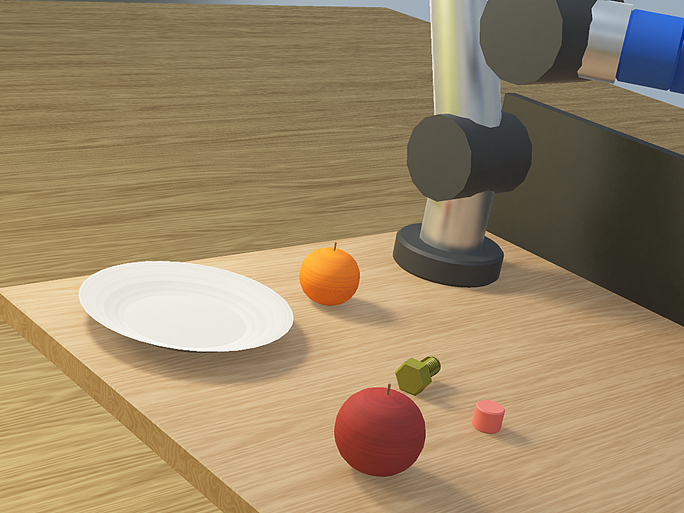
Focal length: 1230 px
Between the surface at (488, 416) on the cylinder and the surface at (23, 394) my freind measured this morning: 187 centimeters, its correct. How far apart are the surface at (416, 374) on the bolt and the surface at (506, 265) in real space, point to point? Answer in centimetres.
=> I get 59.2 centimeters.
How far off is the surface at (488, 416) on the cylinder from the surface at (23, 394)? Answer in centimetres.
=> You said it's 187 centimeters.
